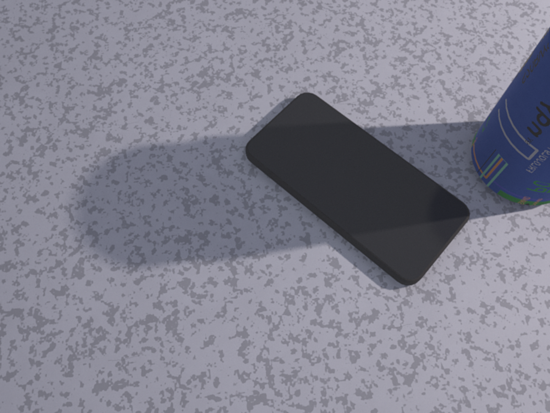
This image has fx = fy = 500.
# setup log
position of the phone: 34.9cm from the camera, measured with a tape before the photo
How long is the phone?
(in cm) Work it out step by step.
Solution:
Depth = 34.9 cm (from the question)
Edge pixels: (275, 116), (442, 251)
Span in the image = sqrt((442 - 275)^2 + (251 - 116)^2) = 215 px
Real span = depth * span in the image / focal length = 34.9 * 215 / 500 = 15.0 cm
